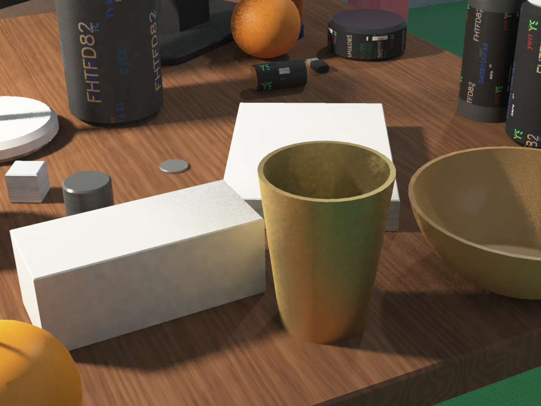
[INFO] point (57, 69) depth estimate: 879mm
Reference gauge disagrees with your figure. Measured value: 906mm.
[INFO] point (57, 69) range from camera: 906mm
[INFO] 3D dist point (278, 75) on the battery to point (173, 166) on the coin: 190mm
